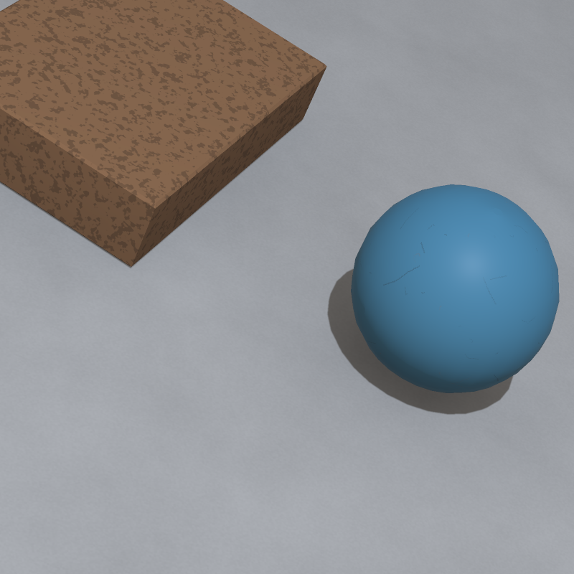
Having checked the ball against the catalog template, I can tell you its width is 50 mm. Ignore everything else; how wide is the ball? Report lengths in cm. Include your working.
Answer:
Physical span ≈ 5.0 cm (your figure)
Answer: 5.0 cm
